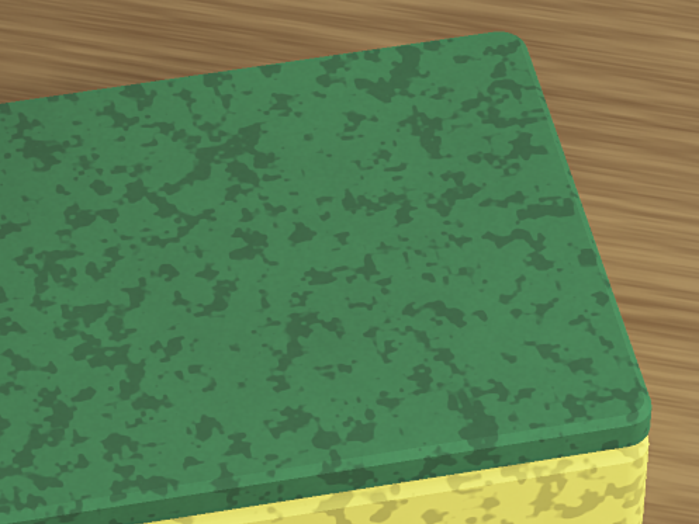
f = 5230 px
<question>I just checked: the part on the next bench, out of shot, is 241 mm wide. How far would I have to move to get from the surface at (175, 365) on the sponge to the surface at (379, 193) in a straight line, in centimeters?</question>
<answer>about 4 cm</answer>
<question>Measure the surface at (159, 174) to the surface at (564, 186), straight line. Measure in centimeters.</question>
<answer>about 5.3 cm</answer>
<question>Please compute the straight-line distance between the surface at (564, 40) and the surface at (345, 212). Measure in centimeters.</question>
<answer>about 8.2 cm</answer>
